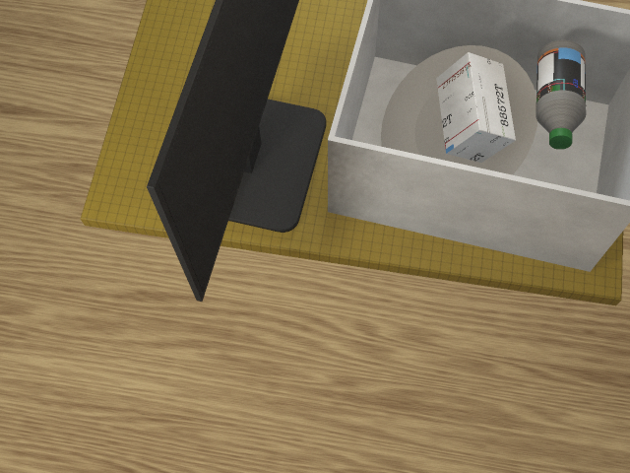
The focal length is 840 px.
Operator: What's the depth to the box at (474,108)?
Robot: Around 1134 mm.
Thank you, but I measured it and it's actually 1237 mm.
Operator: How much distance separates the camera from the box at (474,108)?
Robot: 1237 mm.
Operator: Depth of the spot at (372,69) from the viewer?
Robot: Around 1508 mm.
